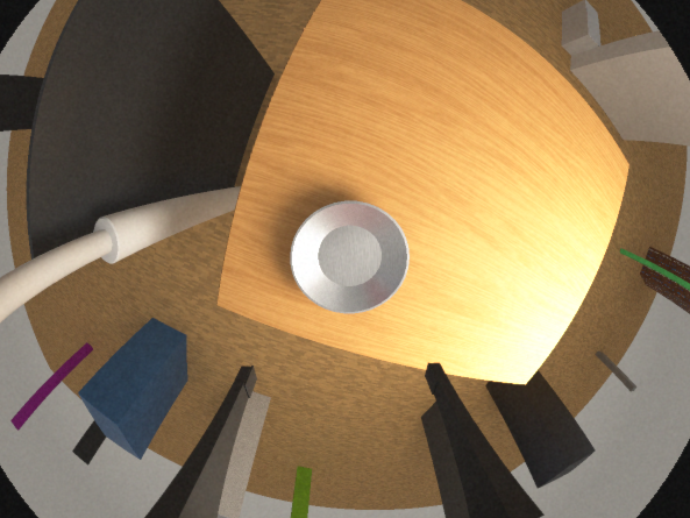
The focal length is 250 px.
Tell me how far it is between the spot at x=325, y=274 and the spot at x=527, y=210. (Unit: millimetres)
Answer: 330
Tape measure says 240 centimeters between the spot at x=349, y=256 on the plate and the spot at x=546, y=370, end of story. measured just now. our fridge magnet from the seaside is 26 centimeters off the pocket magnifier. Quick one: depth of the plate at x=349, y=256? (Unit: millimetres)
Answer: 325
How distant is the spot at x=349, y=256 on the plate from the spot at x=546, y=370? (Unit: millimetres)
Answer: 2400
